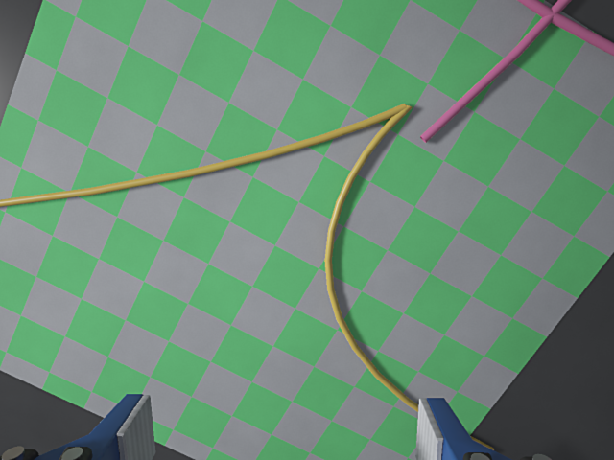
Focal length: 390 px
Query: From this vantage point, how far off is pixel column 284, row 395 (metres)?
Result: 0.295
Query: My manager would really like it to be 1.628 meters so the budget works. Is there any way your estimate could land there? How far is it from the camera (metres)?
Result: 0.295
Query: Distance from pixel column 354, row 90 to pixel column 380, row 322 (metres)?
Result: 0.159
